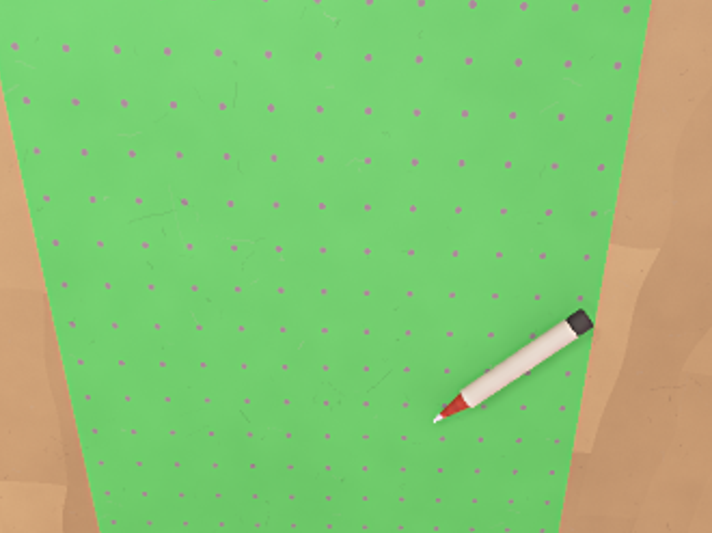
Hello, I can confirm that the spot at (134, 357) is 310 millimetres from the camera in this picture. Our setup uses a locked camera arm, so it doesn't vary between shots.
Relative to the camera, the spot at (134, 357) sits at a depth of 310 millimetres.
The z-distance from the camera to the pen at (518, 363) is 290 millimetres.
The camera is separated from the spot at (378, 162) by 276 millimetres.
